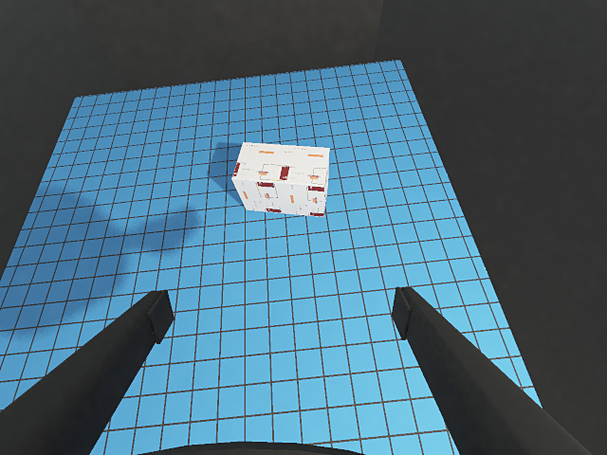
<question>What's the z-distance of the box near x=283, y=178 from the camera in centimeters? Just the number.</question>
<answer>35.1</answer>
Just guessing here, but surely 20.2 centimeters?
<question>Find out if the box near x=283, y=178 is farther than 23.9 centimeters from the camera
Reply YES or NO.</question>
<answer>YES</answer>
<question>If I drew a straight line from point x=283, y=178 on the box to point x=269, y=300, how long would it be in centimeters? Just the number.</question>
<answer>15.9</answer>
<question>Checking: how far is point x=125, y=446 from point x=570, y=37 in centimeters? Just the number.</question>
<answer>296.1</answer>
